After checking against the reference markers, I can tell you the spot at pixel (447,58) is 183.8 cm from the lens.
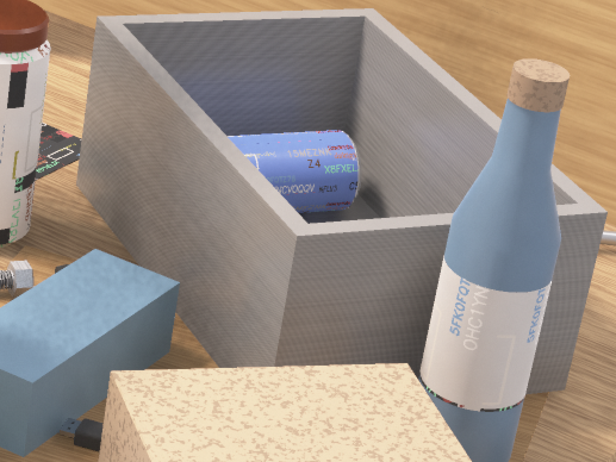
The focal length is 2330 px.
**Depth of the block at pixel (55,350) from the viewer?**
The depth is 124.8 cm.

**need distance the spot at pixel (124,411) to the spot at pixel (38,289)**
Straight line: 19.8 cm.

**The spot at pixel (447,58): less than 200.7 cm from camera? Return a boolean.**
true

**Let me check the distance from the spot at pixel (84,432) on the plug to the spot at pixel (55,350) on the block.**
It comes to 4.7 cm.

